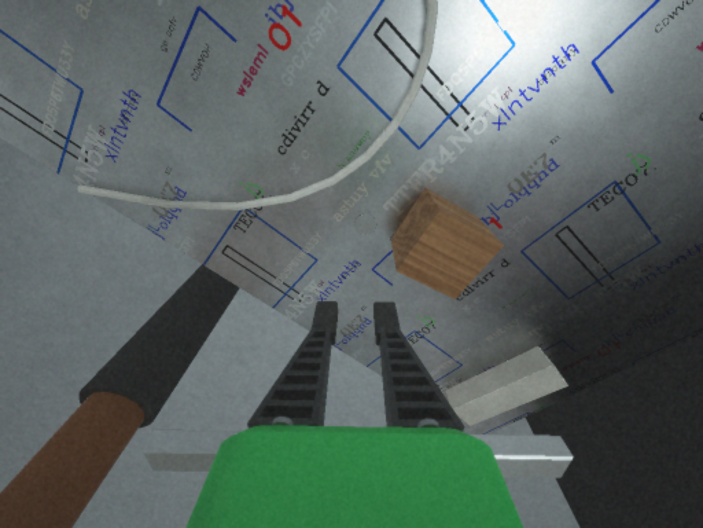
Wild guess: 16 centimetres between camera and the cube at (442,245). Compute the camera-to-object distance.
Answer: 18.8 centimetres.
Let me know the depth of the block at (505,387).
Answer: 29.4 centimetres.
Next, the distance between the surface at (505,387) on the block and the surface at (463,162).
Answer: 23 centimetres.
